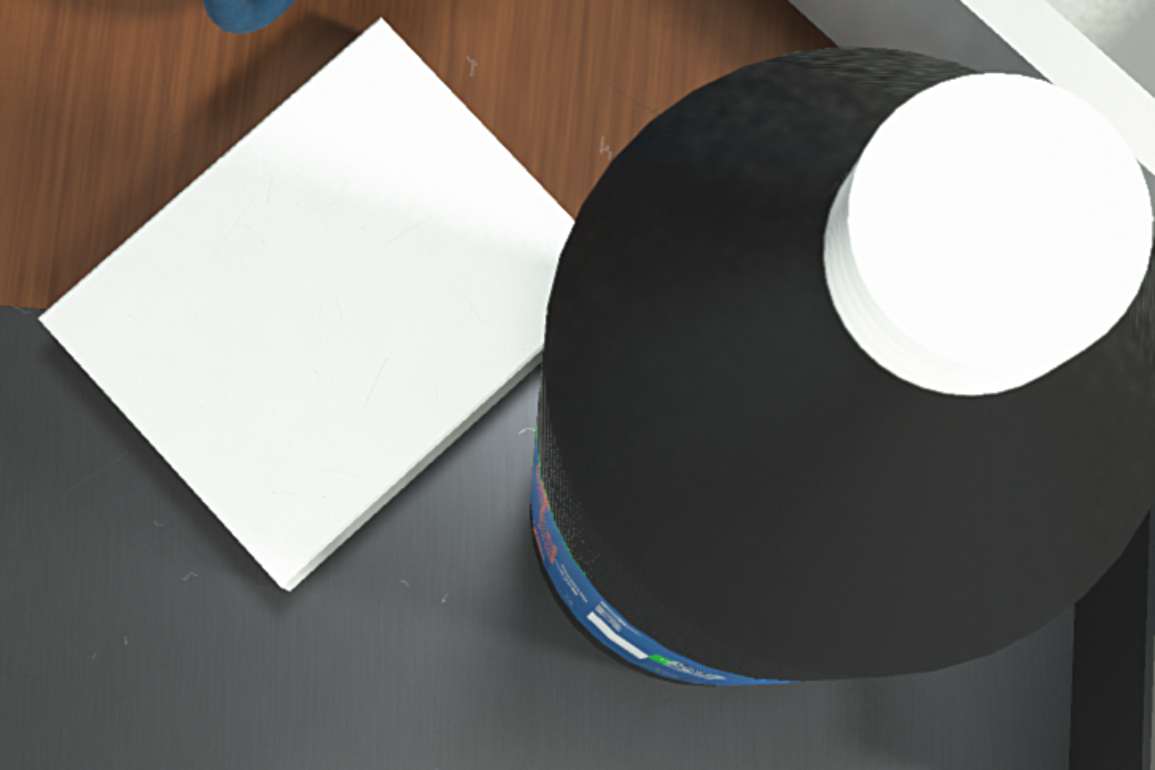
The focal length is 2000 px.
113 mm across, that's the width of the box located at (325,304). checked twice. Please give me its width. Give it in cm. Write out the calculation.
Physical size = 11.3 cm (as stated)
No estimate is needed, so the answer is 11.3 cm.
